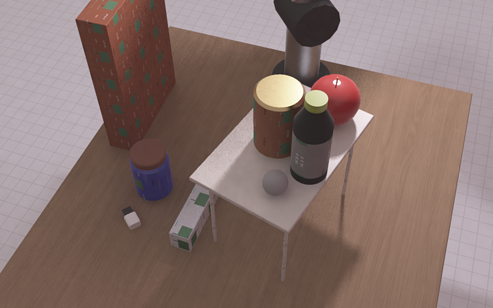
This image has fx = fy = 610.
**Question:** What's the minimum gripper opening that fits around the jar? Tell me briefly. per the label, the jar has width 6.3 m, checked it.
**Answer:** I think there's been a mix-up: it looks like 0.066 m, not 6.3 m.

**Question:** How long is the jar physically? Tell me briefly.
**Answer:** Somewhere around 0.114 m.

